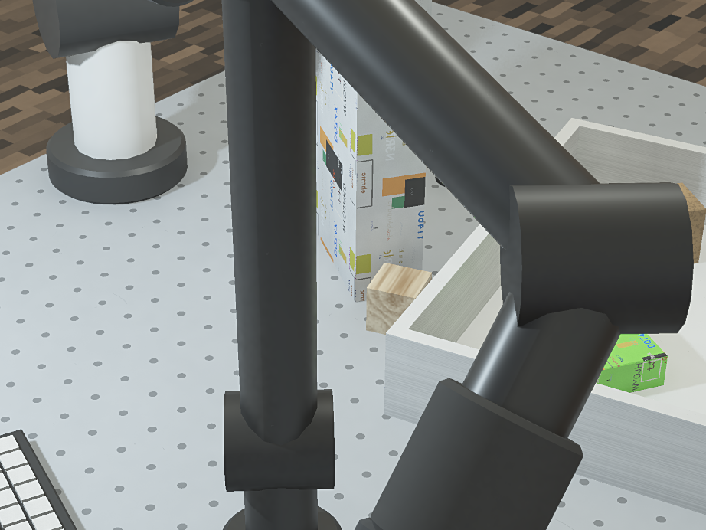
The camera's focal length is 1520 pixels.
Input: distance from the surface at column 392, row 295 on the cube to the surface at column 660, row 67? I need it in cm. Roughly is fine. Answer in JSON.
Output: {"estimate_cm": 225}
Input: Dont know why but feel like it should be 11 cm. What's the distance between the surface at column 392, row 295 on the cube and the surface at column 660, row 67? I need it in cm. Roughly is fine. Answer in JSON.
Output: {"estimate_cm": 225}
